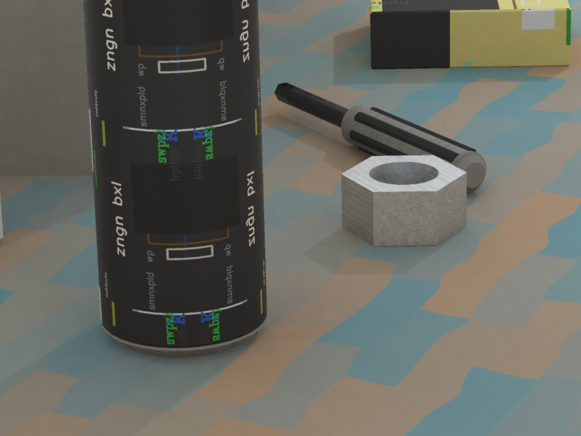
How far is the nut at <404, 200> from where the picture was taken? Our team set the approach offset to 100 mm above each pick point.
About 795 mm from the camera.

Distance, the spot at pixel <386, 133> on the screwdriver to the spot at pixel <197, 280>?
My estimate is 192 mm.

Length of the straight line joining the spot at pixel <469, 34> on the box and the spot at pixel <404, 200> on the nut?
Approximately 217 mm.

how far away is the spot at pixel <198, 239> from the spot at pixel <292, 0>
I get 434 mm.

